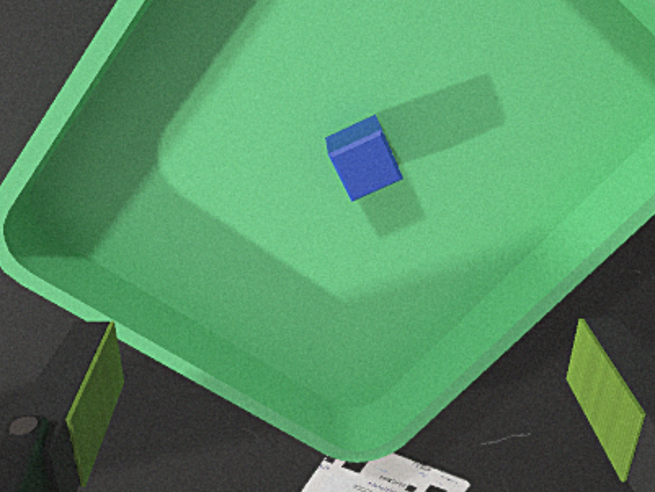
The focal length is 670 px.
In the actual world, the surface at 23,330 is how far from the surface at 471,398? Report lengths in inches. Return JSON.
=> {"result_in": 9.2}
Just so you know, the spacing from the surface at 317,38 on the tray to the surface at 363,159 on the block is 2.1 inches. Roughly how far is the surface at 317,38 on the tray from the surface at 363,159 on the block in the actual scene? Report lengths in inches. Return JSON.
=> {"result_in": 2.1}
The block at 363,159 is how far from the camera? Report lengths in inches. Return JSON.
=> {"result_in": 10.8}
